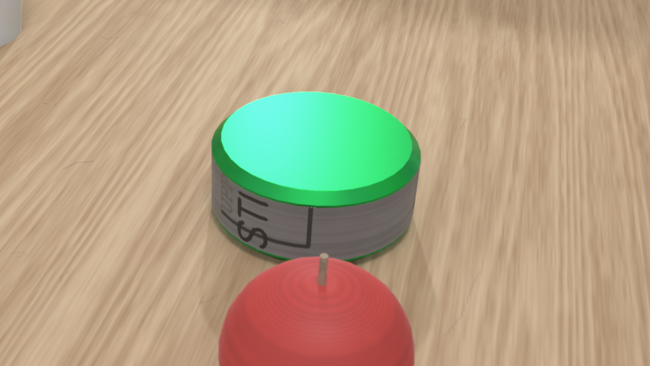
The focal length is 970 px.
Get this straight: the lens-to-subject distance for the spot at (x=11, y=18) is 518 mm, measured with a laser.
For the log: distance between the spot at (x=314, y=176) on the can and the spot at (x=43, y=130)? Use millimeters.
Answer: 153
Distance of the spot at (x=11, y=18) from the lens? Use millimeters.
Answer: 518
